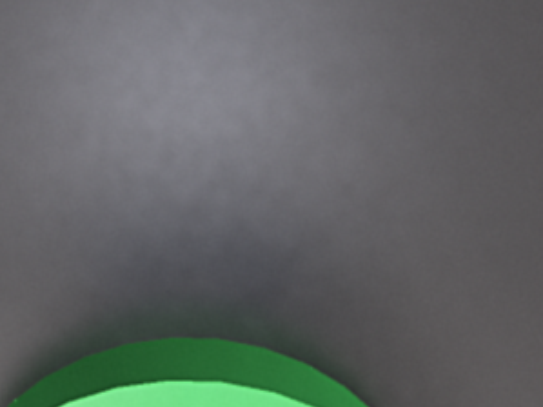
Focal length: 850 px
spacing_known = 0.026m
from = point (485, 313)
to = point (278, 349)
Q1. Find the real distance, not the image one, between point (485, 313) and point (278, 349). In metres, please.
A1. 0.026

